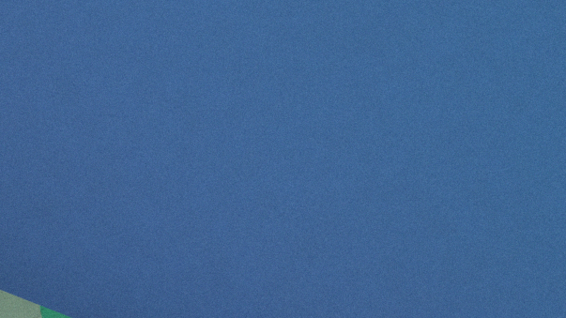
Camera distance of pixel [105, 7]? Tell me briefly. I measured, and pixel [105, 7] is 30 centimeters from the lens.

I'll go with the given 30 centimeters.

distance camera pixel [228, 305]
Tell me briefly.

The camera is 36 centimeters from pixel [228, 305].

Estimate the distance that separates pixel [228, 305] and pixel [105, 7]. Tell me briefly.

10 centimeters

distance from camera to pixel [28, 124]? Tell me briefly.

34 centimeters from the camera.

